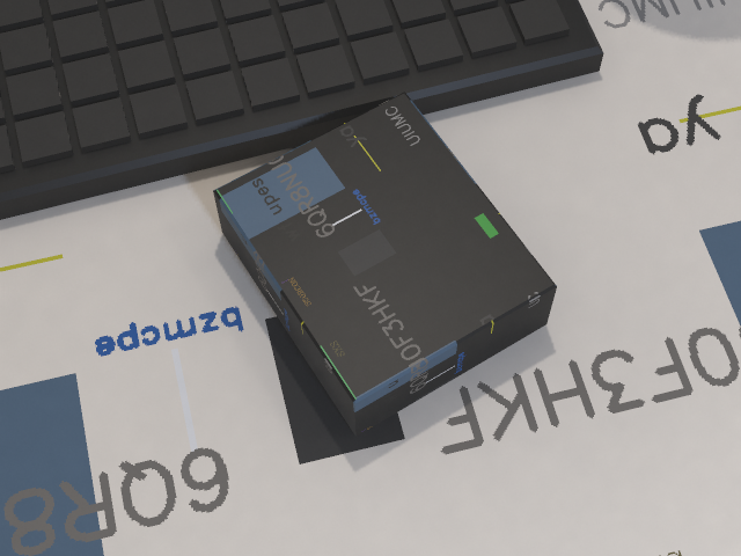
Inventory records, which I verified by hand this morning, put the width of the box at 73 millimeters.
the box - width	73 millimeters
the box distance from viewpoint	371 millimeters
